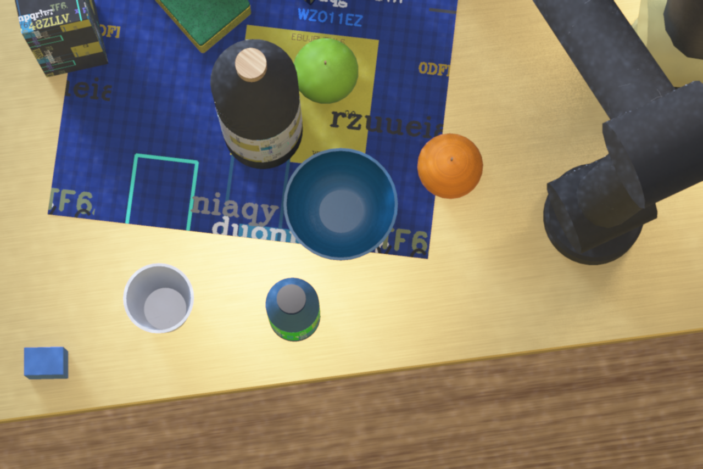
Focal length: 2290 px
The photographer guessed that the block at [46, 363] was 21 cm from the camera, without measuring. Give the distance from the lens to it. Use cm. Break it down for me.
Physical size ≈ 4.6 cm
Opposite edges: (24, 363), (67, 363)
Size in pixels = 67 - 24 = 43 px
Depth = focal length * physical size / size in pixels = 2290 * 4.6 / 43 = 245.0 cm
